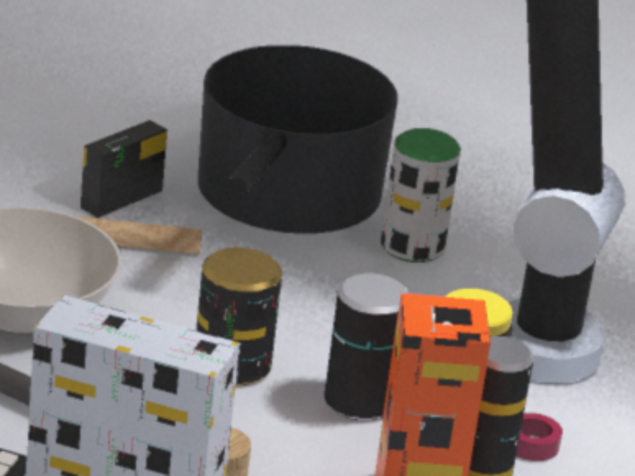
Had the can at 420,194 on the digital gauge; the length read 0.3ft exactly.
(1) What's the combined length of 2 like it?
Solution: Going by the figure you gave, it's 0.6ft.
